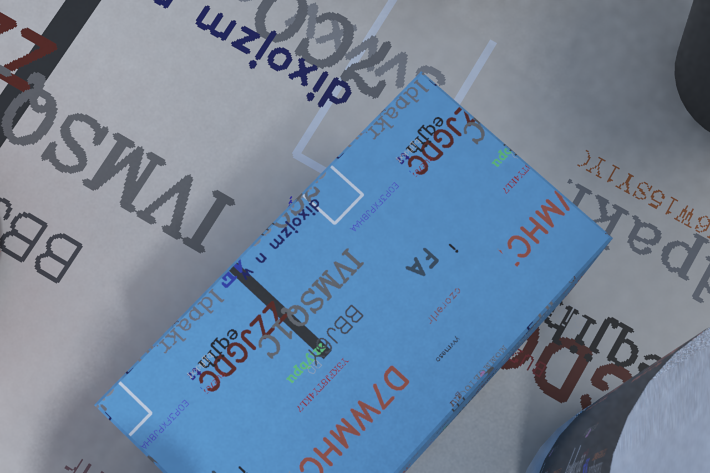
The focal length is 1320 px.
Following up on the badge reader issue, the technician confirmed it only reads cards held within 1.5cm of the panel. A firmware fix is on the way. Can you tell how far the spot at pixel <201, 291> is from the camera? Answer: 41.3cm
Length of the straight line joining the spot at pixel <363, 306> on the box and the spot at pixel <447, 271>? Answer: 2.3cm
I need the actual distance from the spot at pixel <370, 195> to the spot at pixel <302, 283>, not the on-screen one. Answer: 2.9cm
